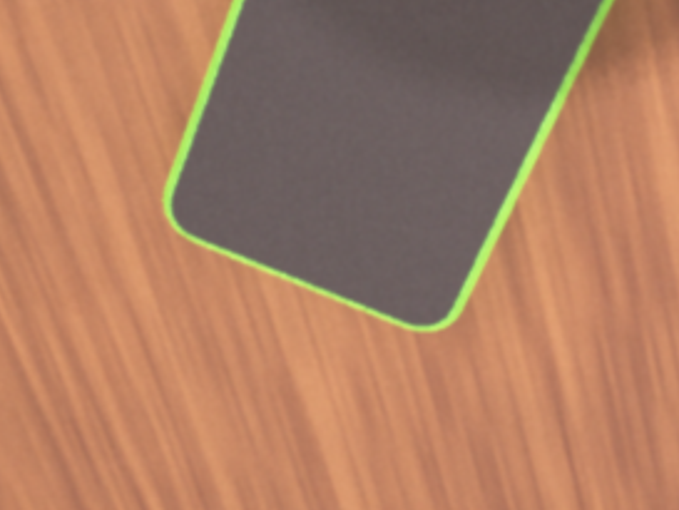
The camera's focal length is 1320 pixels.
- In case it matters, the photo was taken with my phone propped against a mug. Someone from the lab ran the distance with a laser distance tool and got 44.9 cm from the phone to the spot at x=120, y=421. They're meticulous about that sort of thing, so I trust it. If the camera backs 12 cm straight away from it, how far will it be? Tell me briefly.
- Going by the figure you gave, it's 56.9 cm.
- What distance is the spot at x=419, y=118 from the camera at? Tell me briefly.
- That's 36.4 cm.
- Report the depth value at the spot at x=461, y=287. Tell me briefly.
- The depth is 38.7 cm.
